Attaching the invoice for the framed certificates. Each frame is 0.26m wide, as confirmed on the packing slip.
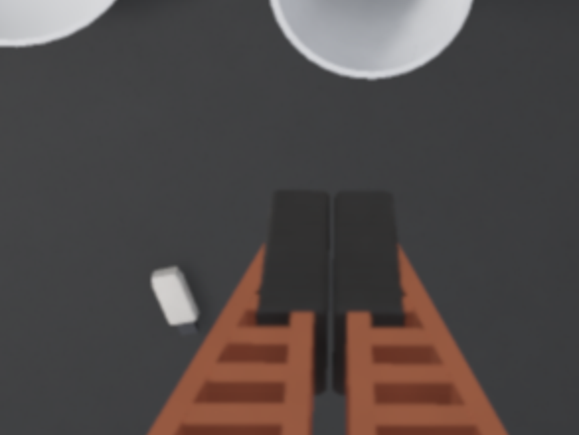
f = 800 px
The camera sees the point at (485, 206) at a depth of 0.485m.
